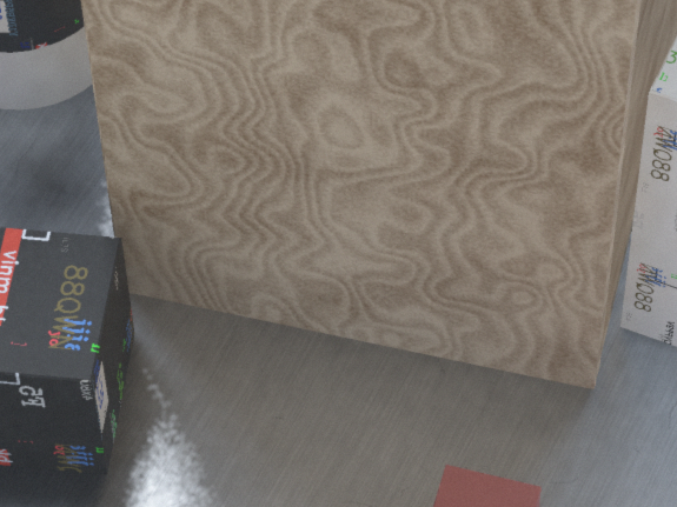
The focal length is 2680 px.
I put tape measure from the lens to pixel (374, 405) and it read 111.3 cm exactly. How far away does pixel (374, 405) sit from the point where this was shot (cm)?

111.3 cm

